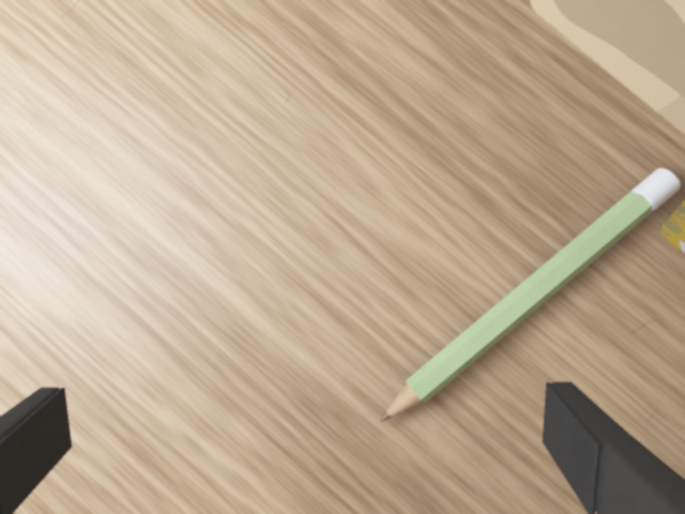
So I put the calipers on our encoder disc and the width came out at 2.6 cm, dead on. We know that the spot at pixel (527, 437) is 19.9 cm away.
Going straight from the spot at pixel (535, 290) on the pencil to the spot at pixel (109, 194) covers 16 cm.
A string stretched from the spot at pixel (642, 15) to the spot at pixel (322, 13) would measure 11.8 cm.
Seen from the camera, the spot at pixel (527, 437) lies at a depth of 19.9 cm.
